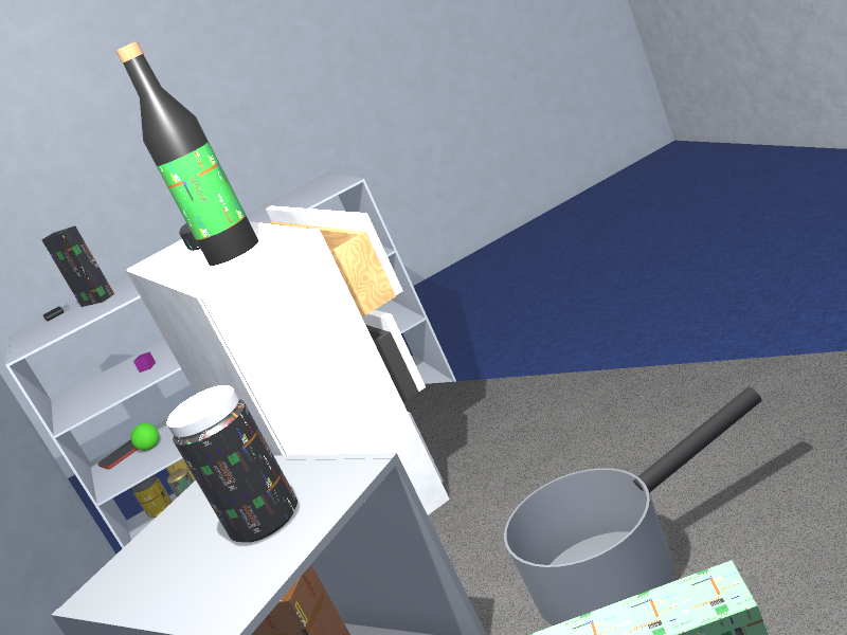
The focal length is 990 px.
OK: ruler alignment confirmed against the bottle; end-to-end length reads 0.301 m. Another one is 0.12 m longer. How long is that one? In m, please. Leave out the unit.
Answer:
0.421
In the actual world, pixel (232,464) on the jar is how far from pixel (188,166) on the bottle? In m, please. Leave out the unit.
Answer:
0.491
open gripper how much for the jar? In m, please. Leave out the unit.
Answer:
0.075
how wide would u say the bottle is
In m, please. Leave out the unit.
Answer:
0.073
